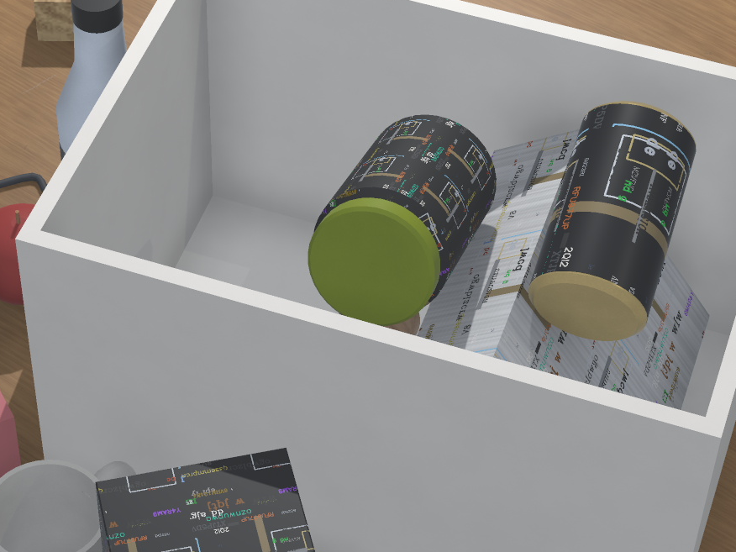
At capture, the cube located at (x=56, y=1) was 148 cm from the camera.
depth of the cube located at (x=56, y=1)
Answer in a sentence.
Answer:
That's given as 148 cm.
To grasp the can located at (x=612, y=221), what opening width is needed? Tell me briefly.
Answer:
6 cm wide.
